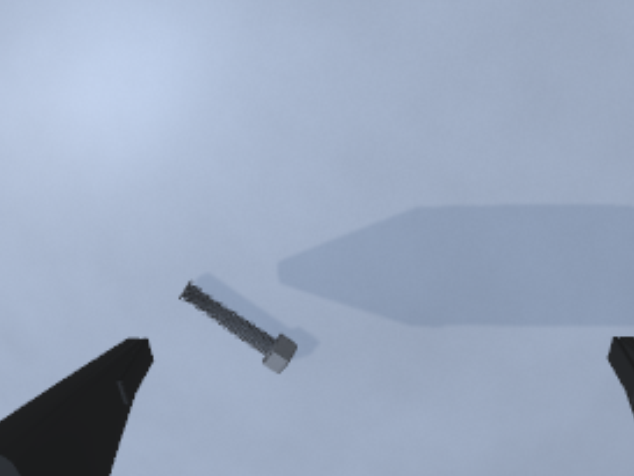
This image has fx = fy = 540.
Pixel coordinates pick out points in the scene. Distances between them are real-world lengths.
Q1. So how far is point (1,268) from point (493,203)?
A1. About 14.9 centimetres.

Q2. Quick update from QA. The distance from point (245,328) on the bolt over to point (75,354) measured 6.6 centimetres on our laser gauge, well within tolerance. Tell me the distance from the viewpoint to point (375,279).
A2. About 13.5 centimetres.

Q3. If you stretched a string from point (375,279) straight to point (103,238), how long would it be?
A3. About 7.6 centimetres.

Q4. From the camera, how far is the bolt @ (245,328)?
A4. About 13.9 centimetres.

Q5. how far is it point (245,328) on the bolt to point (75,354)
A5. 6.6 centimetres.

